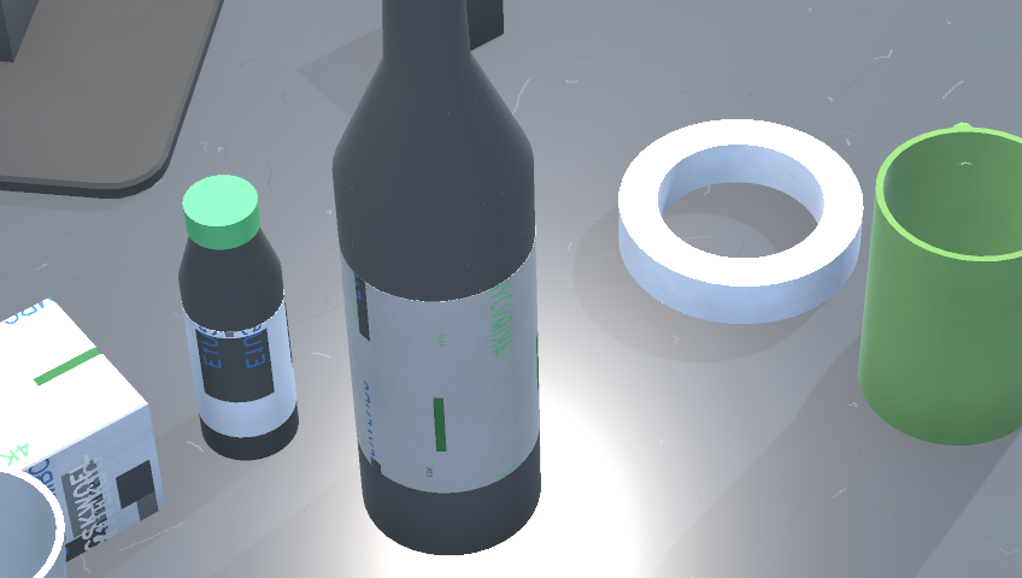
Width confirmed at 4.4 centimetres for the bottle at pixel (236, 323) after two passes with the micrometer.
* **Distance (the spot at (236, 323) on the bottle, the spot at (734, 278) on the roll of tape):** 24.9 centimetres
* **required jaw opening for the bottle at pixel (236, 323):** 4.4 centimetres
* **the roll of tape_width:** 11.7 centimetres
